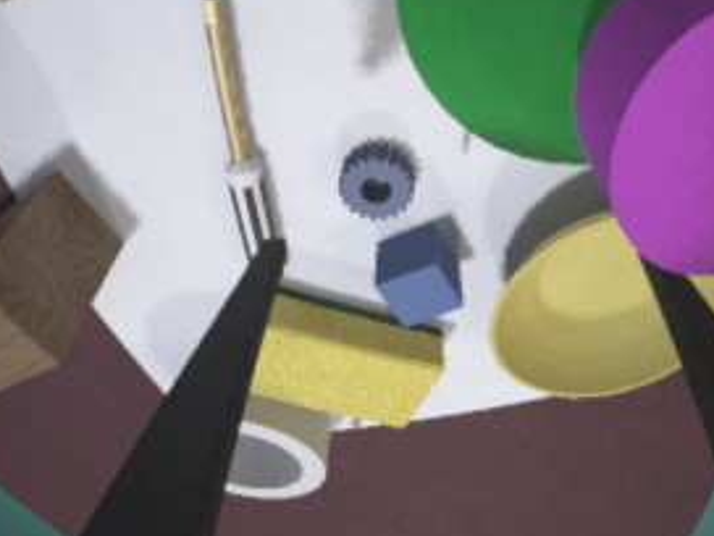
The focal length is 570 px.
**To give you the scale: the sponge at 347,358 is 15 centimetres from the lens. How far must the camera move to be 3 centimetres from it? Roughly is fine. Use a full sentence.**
It works out to 12 centimetres.

